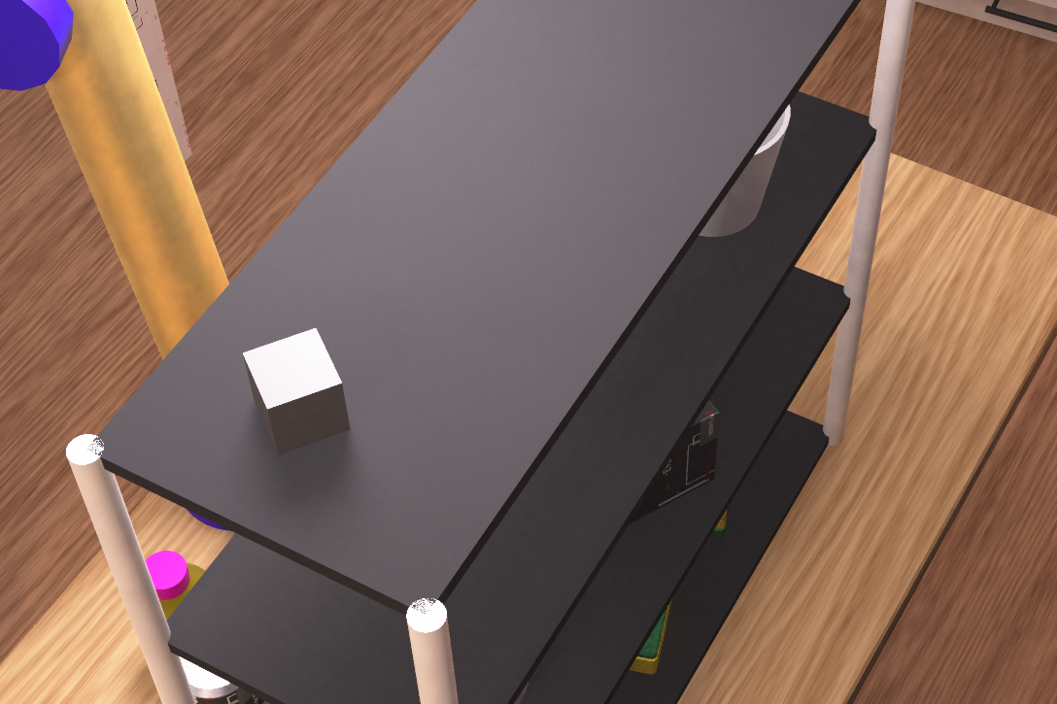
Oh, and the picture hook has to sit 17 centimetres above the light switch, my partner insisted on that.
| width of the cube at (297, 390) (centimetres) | 4 |
